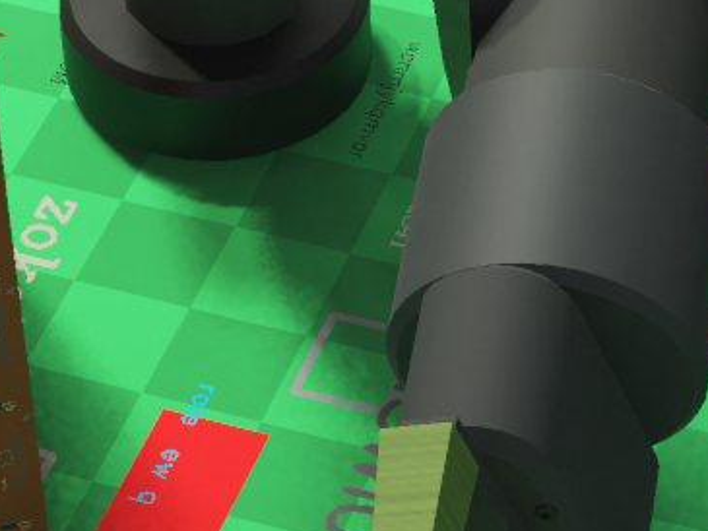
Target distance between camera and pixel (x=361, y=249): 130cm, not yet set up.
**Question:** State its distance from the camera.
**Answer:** 129cm

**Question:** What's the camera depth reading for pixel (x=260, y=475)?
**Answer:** 122cm

